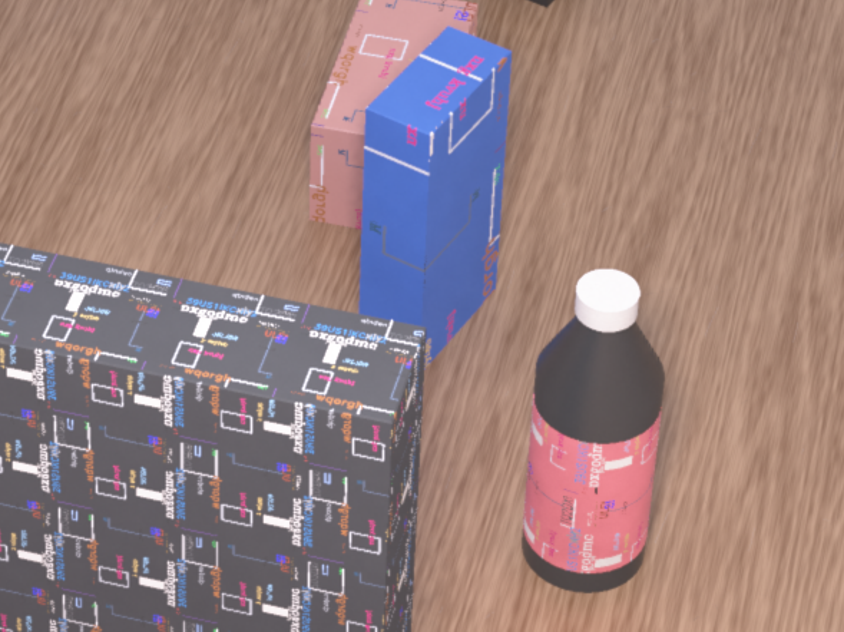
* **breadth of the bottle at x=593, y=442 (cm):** 6
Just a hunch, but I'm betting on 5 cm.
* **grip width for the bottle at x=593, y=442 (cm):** 6
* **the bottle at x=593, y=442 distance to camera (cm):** 162
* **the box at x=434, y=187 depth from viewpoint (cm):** 173
